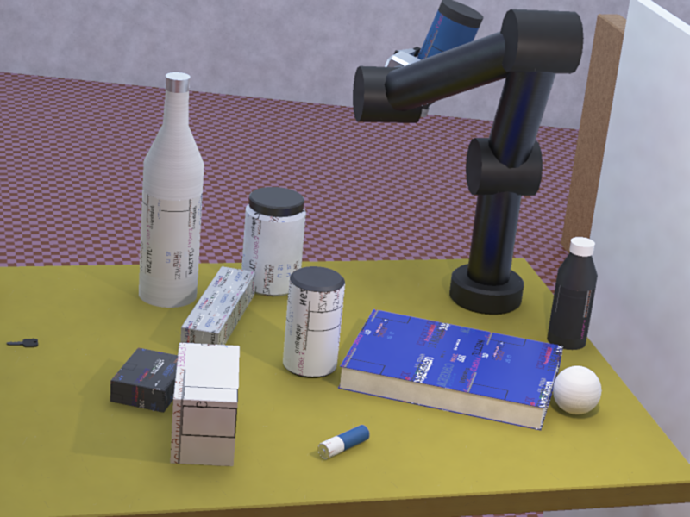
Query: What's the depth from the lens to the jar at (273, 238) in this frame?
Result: 1.99 metres
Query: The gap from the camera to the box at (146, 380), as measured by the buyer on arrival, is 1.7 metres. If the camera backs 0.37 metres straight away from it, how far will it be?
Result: 2.07 metres
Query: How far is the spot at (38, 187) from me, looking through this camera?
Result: 4.24 metres
